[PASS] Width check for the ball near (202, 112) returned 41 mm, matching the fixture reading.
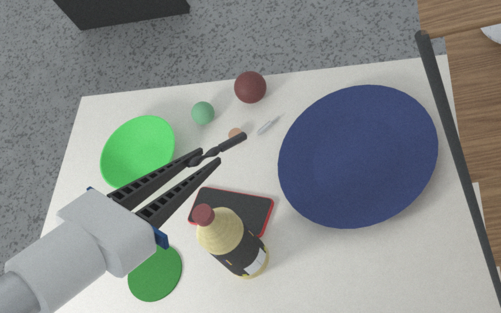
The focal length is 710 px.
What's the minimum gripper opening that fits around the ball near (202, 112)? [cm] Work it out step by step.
Real size = 4.1 cm (given)
So the width is 4.1 cm.
